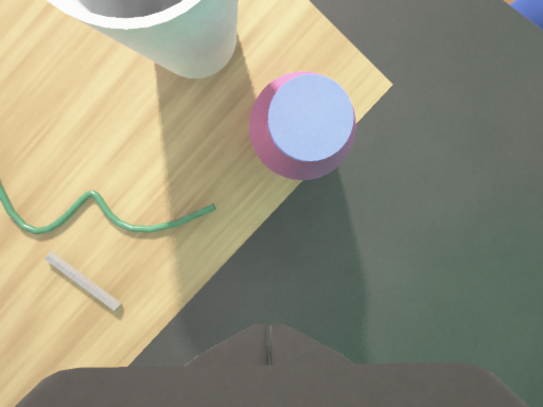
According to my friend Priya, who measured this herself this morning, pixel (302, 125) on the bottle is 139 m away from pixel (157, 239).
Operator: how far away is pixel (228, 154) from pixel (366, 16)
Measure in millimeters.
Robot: Straight line: 115 millimetres.
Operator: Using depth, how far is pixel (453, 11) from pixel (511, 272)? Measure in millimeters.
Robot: They're about 166 millimetres apart.
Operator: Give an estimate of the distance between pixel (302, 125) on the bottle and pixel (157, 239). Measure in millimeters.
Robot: It looks closer to 139 millimetres, so I'd double-check that 139 m.
